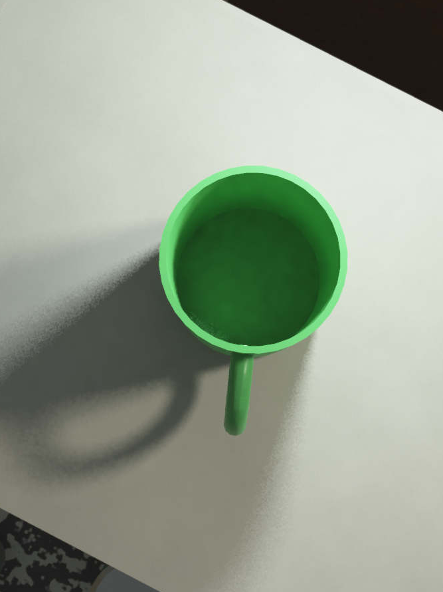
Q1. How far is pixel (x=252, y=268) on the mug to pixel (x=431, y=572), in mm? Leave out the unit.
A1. 177

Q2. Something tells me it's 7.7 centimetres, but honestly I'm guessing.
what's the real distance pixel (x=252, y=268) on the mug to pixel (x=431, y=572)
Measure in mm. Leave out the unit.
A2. 177

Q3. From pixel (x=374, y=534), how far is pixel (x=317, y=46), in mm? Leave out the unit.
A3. 1026

